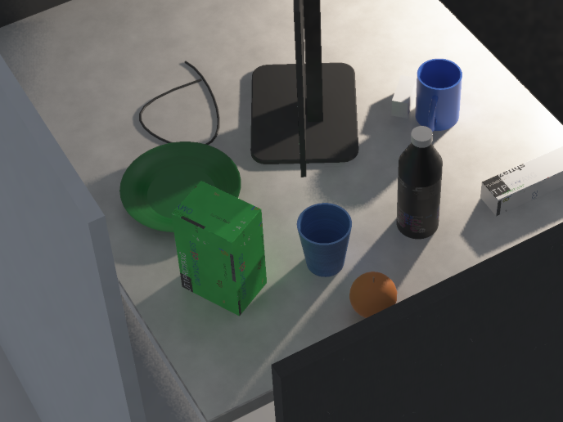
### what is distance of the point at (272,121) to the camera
approximately 2.31 m

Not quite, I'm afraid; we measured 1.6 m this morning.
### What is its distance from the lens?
1.6 m

